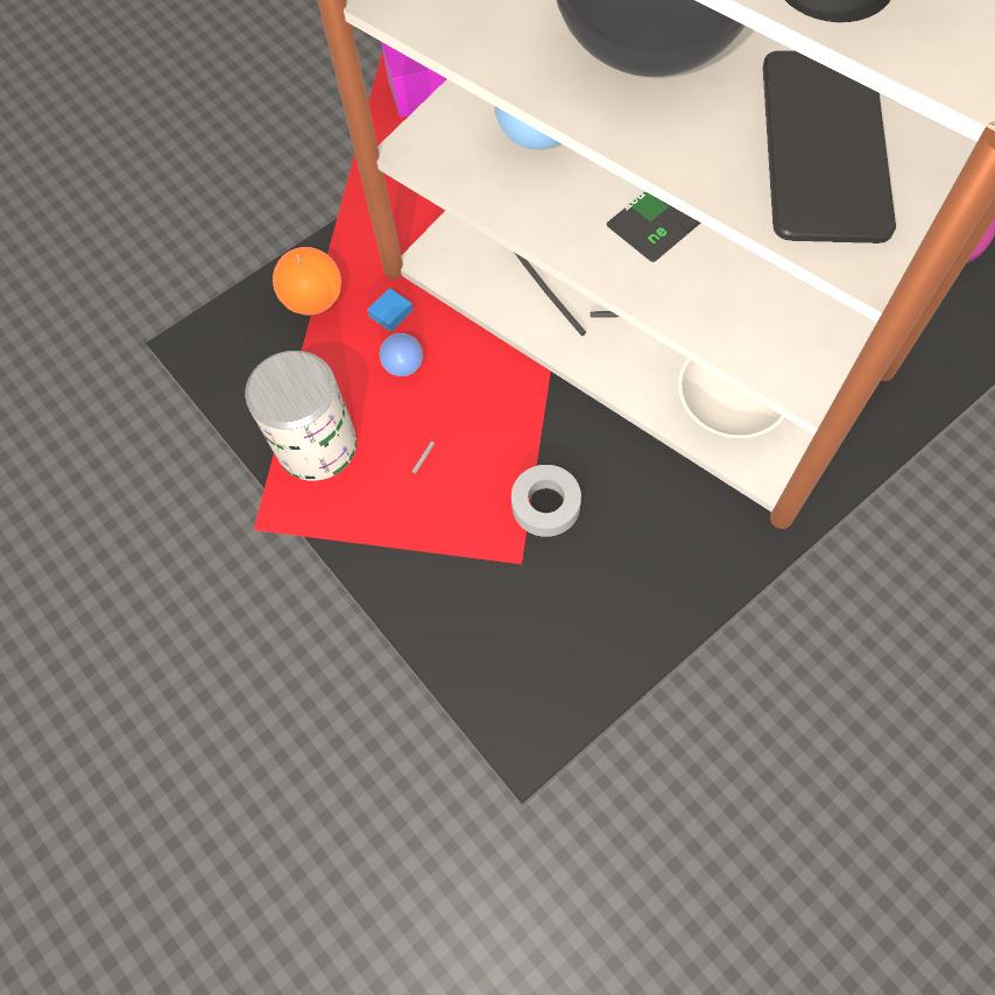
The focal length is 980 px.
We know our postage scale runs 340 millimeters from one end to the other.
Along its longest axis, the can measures 120 millimeters.
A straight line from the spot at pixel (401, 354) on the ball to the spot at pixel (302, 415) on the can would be 141 millimeters long.
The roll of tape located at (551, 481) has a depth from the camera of 872 millimeters.
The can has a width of 71 millimeters.
